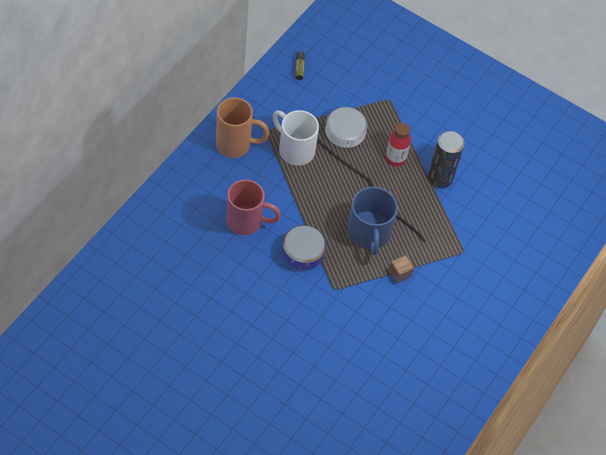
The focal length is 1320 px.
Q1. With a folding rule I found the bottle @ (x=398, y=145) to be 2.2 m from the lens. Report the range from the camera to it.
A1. 2.2 m

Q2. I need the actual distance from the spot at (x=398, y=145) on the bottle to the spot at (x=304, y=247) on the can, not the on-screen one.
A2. 0.24 m

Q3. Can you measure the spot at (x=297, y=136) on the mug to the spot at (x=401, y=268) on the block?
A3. 0.32 m

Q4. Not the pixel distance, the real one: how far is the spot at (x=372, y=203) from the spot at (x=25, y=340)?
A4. 0.6 m

